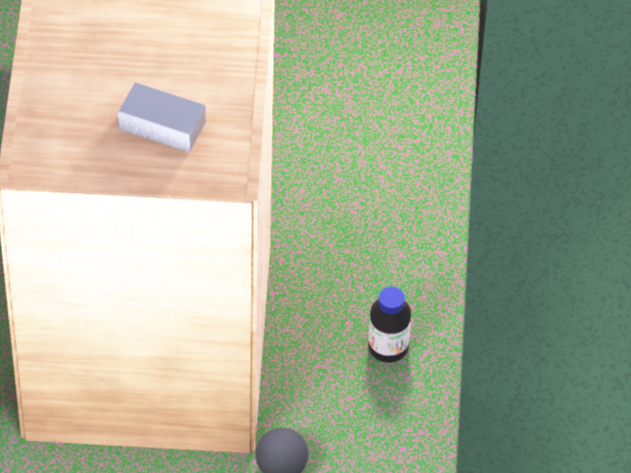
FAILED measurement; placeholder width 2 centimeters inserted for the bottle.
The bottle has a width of 5 centimeters.
